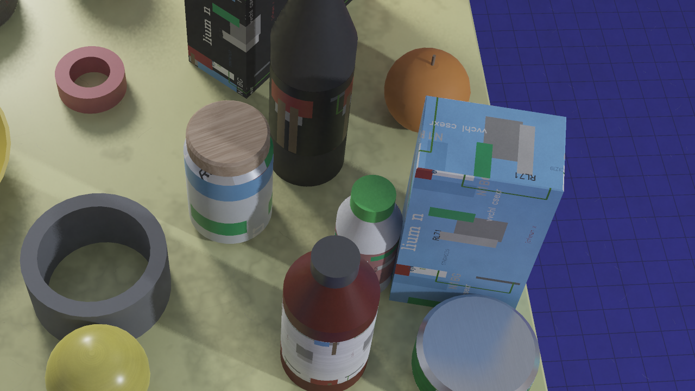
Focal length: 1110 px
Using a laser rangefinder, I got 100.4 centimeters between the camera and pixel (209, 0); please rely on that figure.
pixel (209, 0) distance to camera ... 100.4 centimeters.
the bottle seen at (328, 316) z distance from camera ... 81.6 centimeters.
